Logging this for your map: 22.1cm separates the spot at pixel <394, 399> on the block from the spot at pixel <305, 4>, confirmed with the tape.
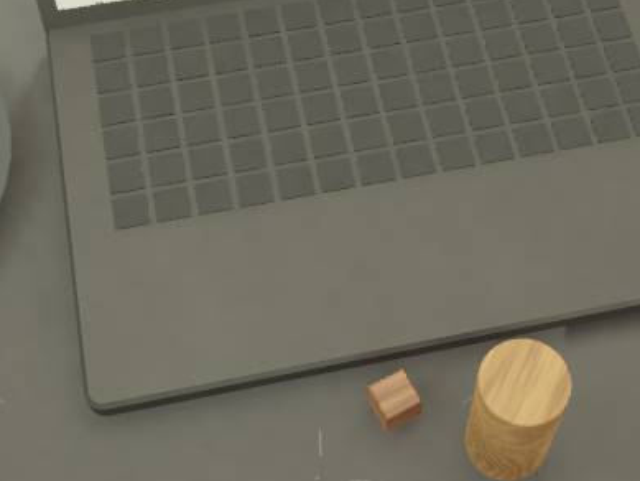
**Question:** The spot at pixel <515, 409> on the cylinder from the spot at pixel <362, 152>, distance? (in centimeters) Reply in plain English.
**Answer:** 17.3cm

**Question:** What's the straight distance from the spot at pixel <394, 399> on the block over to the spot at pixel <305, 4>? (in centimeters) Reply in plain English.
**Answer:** I get 22.1cm.

